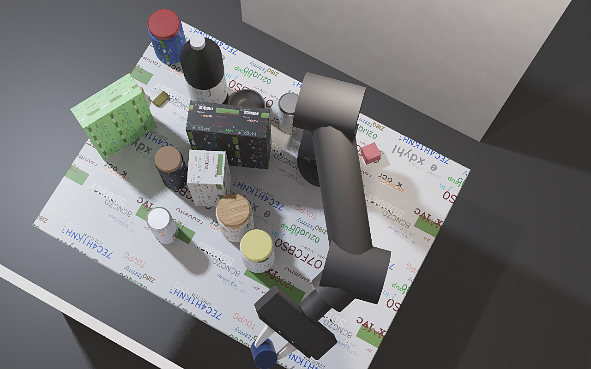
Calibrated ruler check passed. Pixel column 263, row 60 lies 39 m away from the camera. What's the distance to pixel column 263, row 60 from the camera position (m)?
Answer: About 2.78 m, going by the photo. Is 39 m a typo?
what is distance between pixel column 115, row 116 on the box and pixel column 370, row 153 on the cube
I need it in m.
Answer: That's roughly 0.57 m.
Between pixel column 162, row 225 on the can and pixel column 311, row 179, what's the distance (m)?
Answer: Straight line: 0.35 m.
